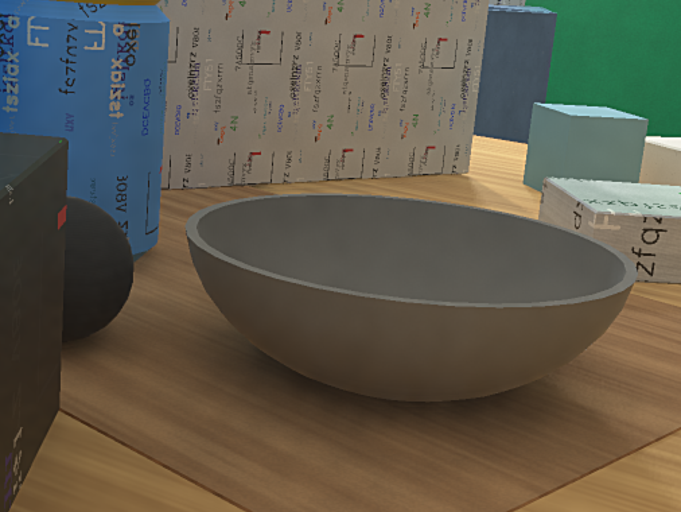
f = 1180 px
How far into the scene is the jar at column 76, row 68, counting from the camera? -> Roughly 14.4 in from the viewpoint.
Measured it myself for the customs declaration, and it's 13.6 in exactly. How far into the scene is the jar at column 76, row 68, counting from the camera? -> That's 13.6 in.
